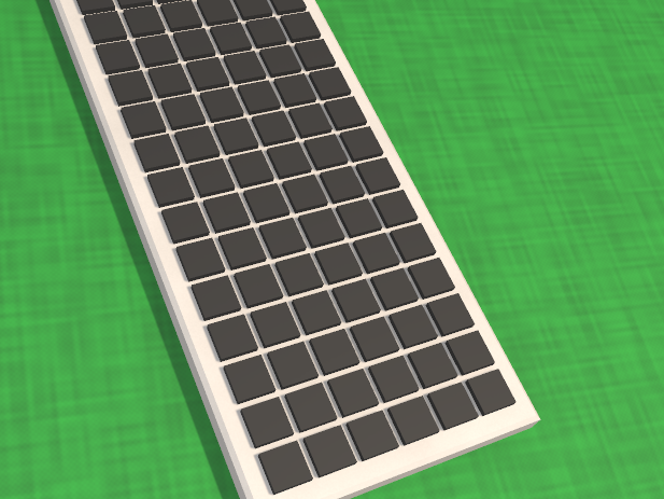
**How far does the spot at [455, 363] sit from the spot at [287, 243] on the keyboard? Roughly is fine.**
around 9 centimeters

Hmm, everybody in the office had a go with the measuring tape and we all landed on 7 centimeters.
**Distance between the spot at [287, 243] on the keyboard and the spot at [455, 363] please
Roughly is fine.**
7 centimeters

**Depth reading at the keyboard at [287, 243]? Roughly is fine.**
around 32 centimeters

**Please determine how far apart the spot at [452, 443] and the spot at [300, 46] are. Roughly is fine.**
around 17 centimeters

